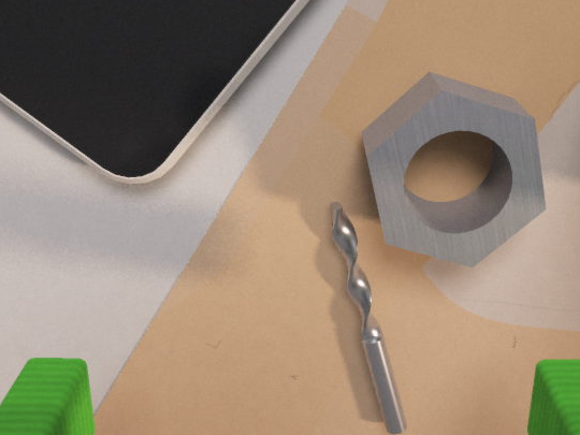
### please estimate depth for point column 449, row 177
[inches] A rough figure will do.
Point column 449, row 177 sits about 6 inches away.

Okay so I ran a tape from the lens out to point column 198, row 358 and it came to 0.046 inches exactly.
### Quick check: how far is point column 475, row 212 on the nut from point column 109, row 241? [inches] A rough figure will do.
3 inches or so.

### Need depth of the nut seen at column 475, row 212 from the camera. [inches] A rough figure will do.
It's about 6 inches away.

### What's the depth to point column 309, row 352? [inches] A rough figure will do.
It's roughly 7 inches from the lens.

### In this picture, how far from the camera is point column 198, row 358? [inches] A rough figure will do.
It looks closer to 7 inches, so I'd double-check that 0.046 inches.

